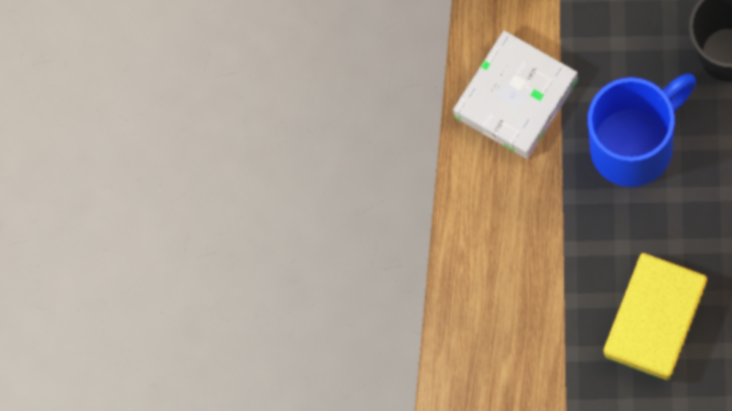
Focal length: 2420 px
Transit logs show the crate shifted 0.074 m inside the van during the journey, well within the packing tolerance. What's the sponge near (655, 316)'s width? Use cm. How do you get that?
Distance from the camera ~ 207.9 cm
Endpoints: (621, 304), (688, 329)
Size in pixels = sqrt((688 - 621)**2 + (329 - 304)**2) = 72 px
True size = distance from the camera * size in pixels / focal length = 207.9 * 72 / 2420 = 6.2 cm
